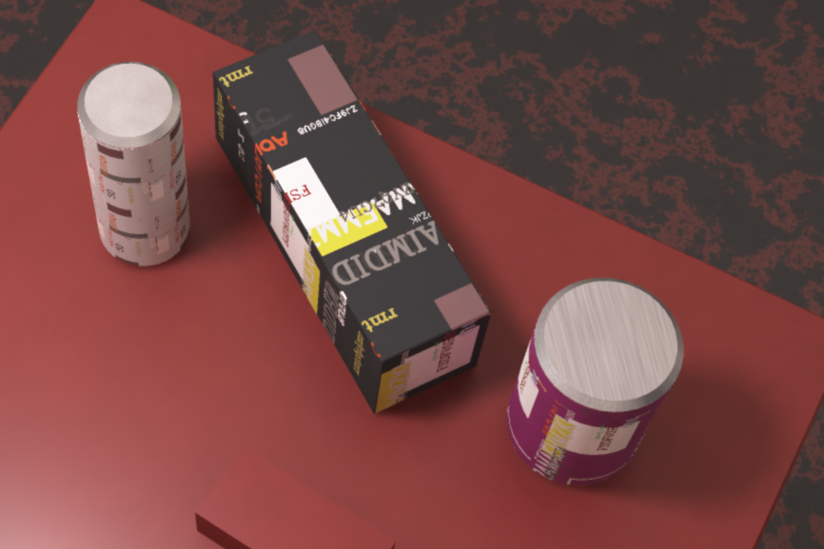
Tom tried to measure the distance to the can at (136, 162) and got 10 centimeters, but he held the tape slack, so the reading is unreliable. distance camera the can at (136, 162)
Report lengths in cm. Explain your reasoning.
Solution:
Actual size ≈ 5.1 cm
Edge pixels: (87, 168), (184, 160)
Apparent size = √((184 - 87)² + (168 - 160)²) = 97 px
Focal length ≈ 1640 px
Distance = focal length × actual size / apparent size = 1640 × 5.1 / 97 = 86.2 cm
